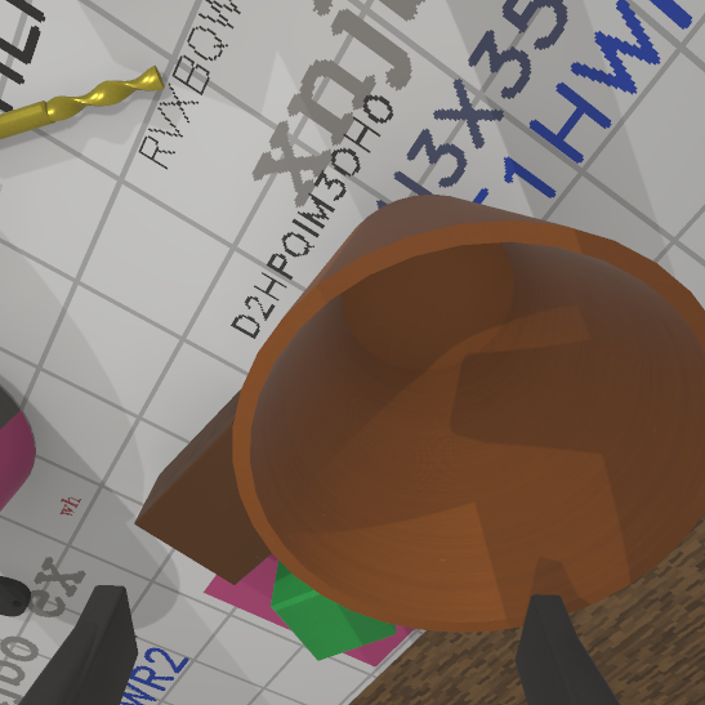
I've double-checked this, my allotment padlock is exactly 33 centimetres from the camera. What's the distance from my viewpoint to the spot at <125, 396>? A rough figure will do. 19 centimetres
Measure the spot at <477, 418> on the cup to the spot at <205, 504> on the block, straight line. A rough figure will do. 9 centimetres
